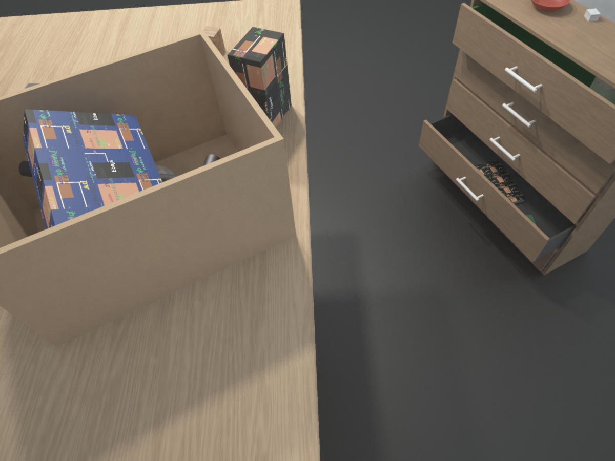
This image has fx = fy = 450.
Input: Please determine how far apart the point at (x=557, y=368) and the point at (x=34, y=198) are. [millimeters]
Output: Approximately 1568 mm
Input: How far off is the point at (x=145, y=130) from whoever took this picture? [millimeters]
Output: Approximately 816 mm
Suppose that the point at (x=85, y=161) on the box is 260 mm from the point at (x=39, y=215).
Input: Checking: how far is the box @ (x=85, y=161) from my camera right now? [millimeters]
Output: Approximately 585 mm
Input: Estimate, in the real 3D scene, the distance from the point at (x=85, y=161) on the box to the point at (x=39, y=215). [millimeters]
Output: 260 mm
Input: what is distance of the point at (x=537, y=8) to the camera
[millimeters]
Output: Approximately 1293 mm
